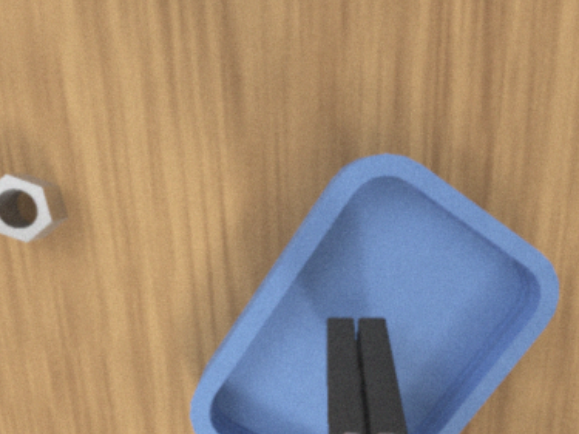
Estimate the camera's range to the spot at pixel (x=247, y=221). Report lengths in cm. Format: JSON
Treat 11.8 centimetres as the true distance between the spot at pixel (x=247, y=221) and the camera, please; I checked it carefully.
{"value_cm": 11.8}
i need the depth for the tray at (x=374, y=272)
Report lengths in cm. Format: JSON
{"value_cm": 11.7}
